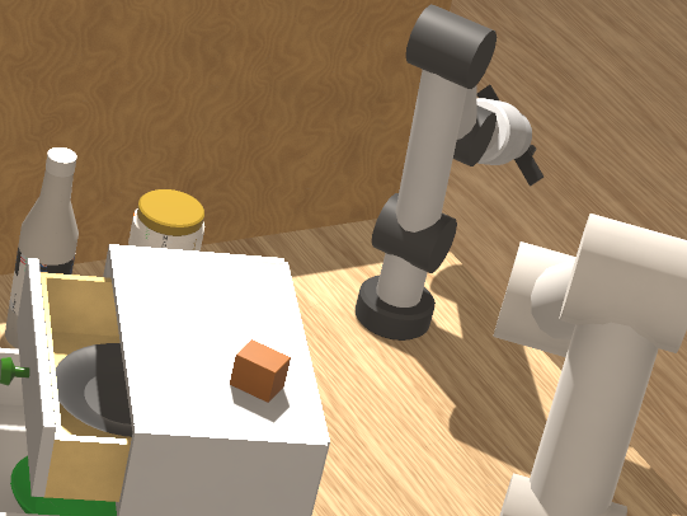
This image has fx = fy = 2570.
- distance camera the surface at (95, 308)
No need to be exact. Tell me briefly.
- 2.6m or so.
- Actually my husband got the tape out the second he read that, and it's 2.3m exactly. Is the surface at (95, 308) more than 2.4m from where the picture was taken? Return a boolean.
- false
